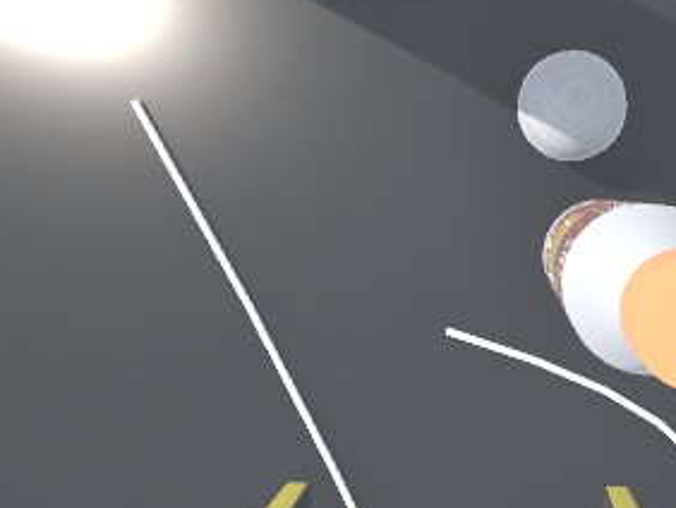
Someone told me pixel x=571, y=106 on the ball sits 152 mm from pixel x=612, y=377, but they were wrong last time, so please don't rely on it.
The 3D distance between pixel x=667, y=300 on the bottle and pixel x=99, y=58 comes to 263 mm.
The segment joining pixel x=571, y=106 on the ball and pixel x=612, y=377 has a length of 124 mm.
